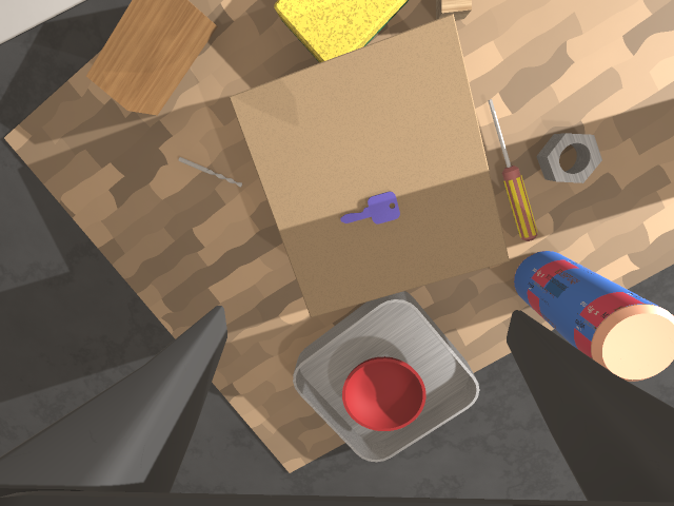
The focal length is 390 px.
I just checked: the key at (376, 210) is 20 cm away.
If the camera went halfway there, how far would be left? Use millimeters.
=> 100 mm.
